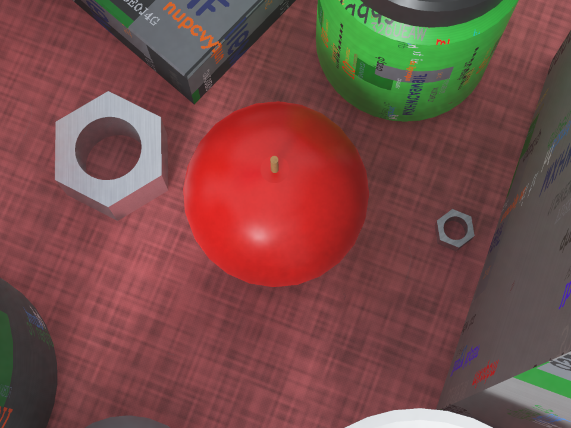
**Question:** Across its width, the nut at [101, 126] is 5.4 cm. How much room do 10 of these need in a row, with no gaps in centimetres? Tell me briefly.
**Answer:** That would be 54 cm.

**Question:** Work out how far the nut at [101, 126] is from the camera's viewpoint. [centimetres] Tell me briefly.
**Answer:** It's 47 cm away.

